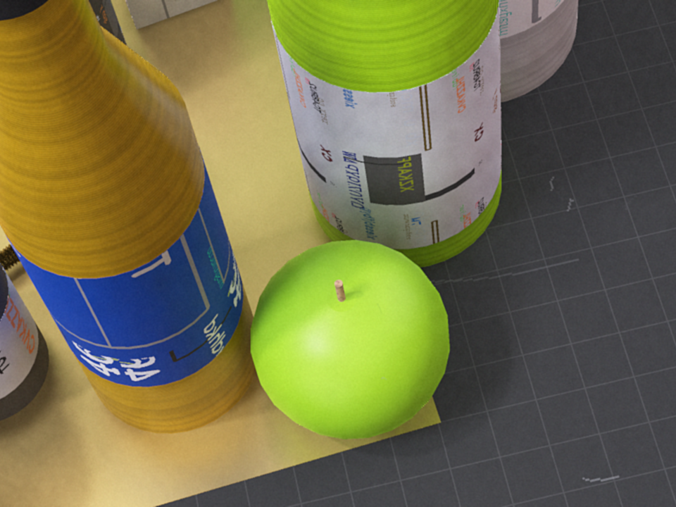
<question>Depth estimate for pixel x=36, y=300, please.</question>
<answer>Around 57.7 centimeters.</answer>
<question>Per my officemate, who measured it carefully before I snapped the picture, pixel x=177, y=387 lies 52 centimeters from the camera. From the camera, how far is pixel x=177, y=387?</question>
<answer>That's 52 centimeters.</answer>
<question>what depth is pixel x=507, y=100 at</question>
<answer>60.1 centimeters from the camera.</answer>
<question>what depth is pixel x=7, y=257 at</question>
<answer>57.7 centimeters.</answer>
